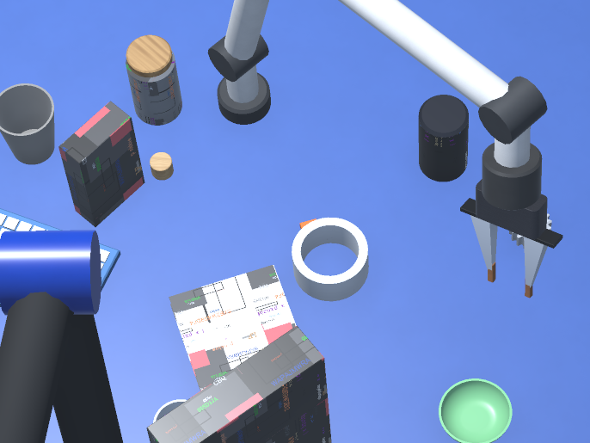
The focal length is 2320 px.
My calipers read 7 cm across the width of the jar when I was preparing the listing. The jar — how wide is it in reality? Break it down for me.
Physical size ≈ 7.0 cm (from the question)
No estimate is needed, so the answer is 7.0 cm.
